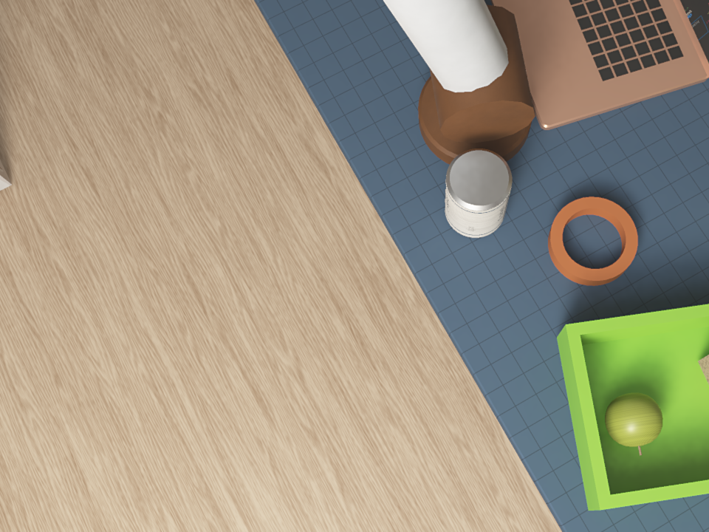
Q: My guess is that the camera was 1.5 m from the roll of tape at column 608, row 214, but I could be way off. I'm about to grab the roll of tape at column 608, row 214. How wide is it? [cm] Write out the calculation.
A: Depth ≈ 108.8 cm
Opposite edges: (552, 225), (633, 257)
Size in pixels = √((633 - 552)² + (257 - 225)²) = 87 px
Focal length ≈ 910 px
Real size = depth · size in pixels / focal length = 108.8 · 87 / 910 = 10.4 cm
